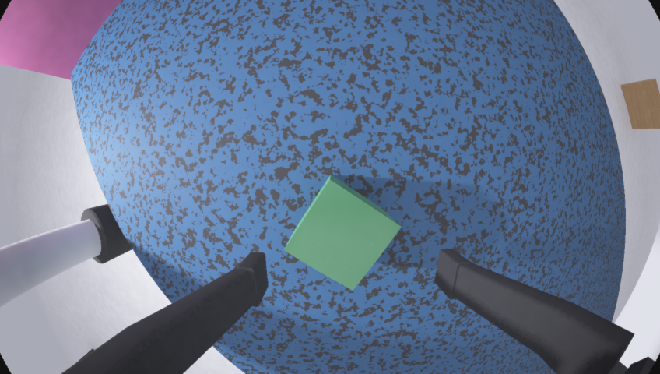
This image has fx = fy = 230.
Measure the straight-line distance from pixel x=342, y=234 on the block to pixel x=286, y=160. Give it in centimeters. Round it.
about 10 cm
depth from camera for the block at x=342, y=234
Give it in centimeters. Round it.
about 16 cm
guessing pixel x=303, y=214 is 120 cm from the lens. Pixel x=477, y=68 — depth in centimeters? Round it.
about 20 cm
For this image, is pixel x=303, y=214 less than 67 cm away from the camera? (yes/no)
yes
